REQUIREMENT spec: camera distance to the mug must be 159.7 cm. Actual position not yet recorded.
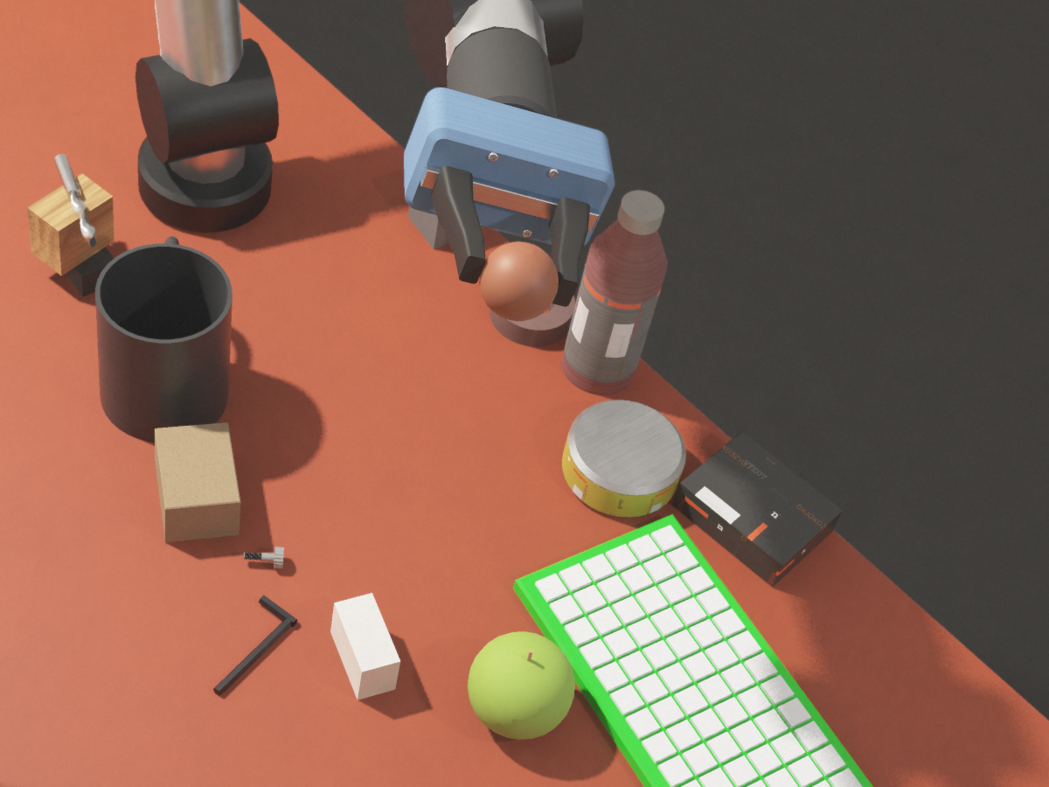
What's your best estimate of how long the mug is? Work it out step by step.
Depth ≈ 125.4 cm
Opposite edges: (161, 243), (169, 427)
Size in the image = sqrt((169 - 161)^2 + (427 - 243)^2) = 184 px
Focal length ≈ 1830 px
Real size = depth * size in the image / focal length = 125.4 * 184 / 1830 = 12.6 cm
